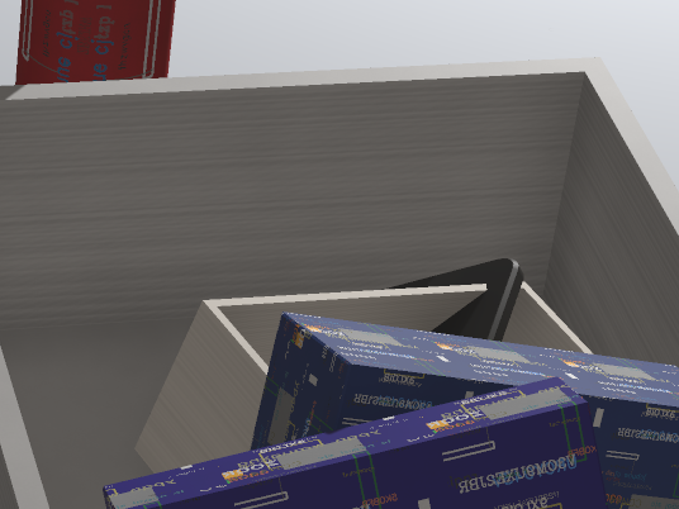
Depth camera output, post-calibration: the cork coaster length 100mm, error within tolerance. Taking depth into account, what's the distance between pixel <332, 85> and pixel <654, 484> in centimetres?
~26.7 centimetres
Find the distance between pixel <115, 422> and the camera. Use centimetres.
~143.2 centimetres
